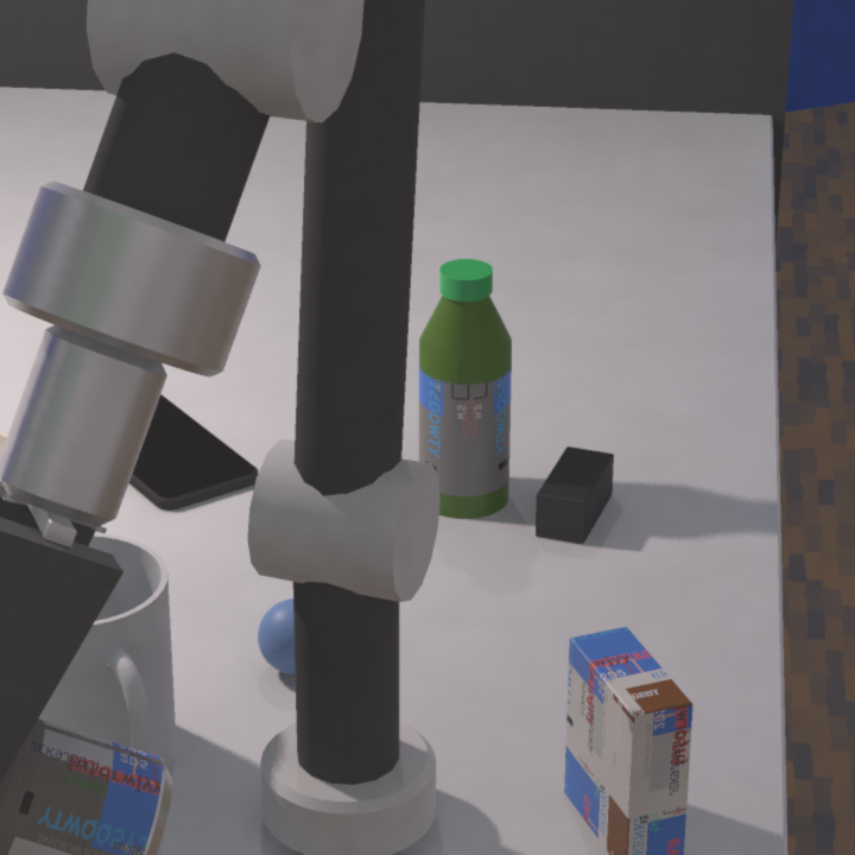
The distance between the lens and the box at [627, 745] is 116.3 centimetres.
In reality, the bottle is 5.1 centimetres wide.
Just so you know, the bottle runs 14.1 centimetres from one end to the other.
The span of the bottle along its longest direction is 14.1 centimetres.
